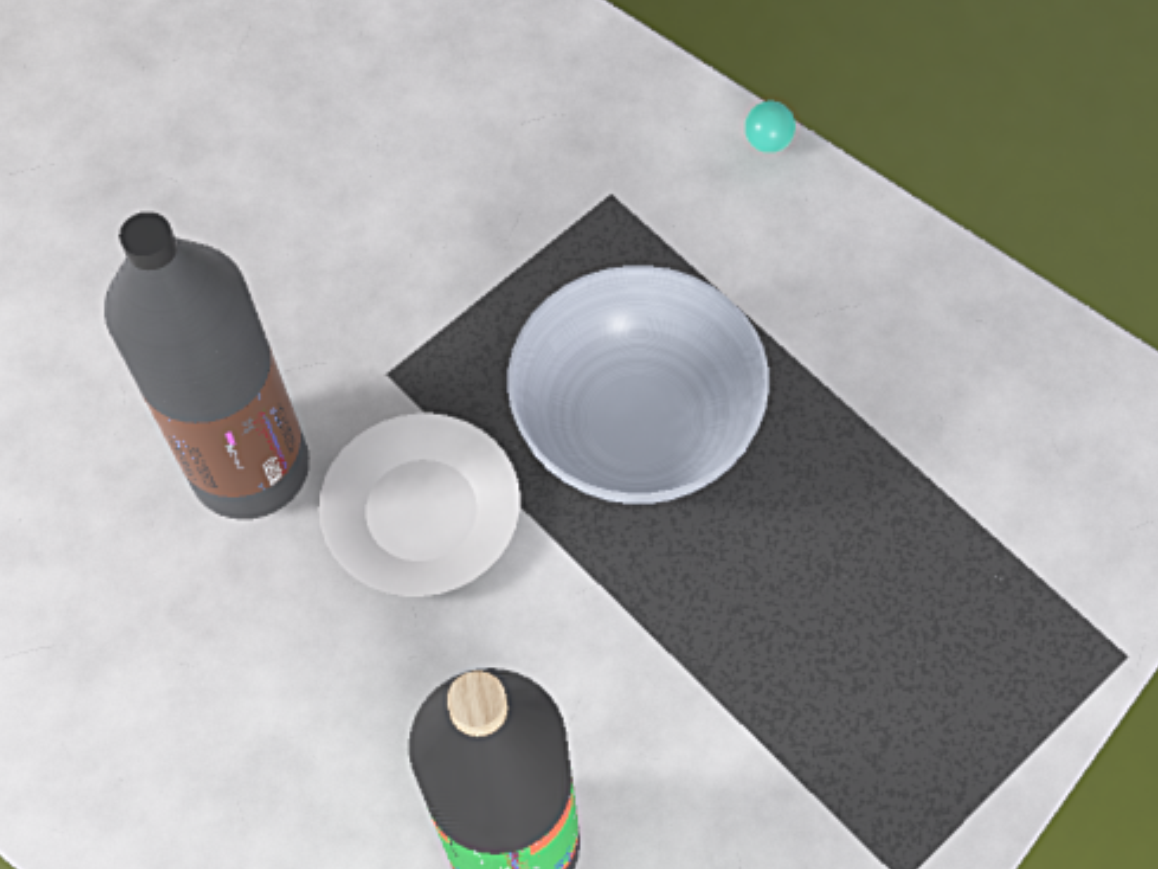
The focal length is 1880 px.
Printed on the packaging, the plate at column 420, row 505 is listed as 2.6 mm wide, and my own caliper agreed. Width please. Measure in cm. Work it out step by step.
2.6 mm can't be right, so I'll go by the picture.
Distance ≈ 134.2 cm
Opposite edges: (320, 505), (517, 505)
Apparent size = 517 − 320 = 197 px
Physical size = distance × apparent size ÷ focal length = 134.2 × 197 ÷ 1880 = 14.1 cm
